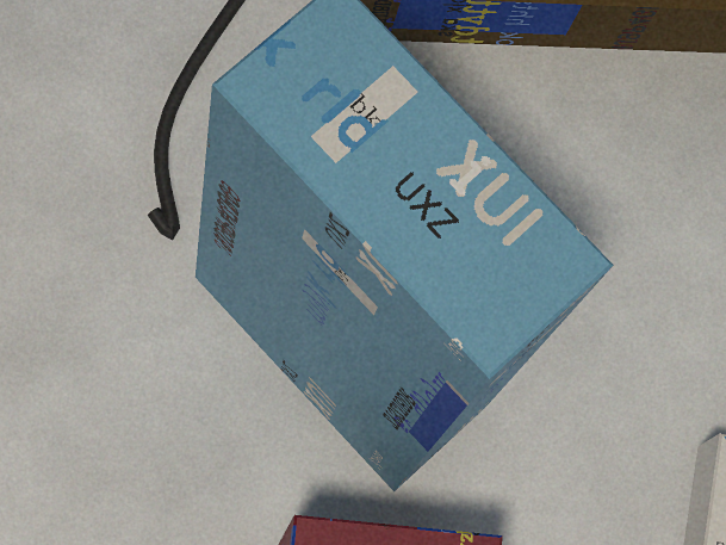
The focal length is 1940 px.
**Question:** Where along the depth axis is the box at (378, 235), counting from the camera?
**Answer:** 44.4 cm

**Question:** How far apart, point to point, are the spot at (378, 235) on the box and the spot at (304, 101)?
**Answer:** 3.6 cm

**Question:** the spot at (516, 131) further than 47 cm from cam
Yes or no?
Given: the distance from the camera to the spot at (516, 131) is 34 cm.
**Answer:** no

